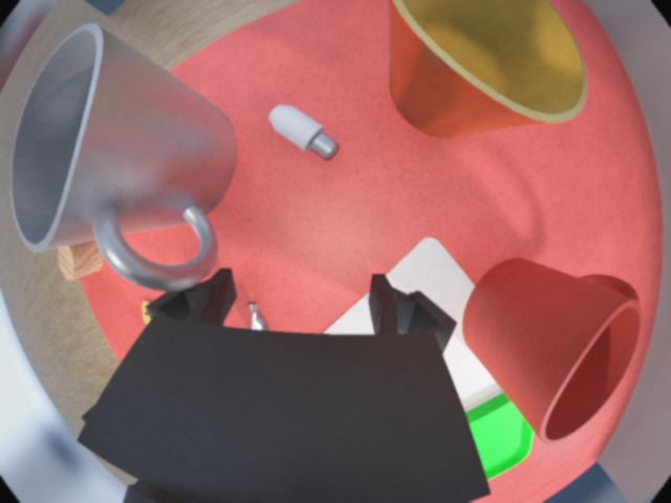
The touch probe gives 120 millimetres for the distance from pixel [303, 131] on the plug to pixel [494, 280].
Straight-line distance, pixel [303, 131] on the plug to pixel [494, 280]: 120 millimetres.
